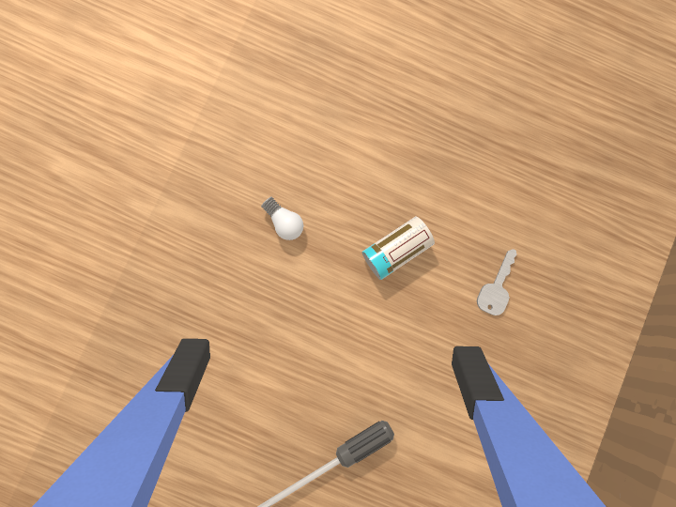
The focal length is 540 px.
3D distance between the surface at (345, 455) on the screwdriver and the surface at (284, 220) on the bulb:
17.8 centimeters
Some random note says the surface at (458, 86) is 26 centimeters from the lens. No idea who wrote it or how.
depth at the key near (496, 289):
42.5 centimeters
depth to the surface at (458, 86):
44.5 centimeters
